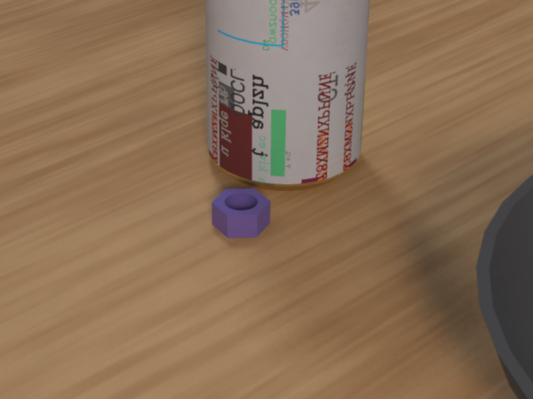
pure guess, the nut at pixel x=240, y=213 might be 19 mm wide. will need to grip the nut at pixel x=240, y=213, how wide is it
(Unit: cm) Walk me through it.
Distance from the camera ~ 37.2 cm
Edge pixels: (212, 213), (270, 213)
Size in pixels = 270 - 212 = 58 px
Focal length ~ 1180 px
Real size = distance from the camera * size in pixels / focal length = 37.2 * 58 / 1180 = 1.8 cm
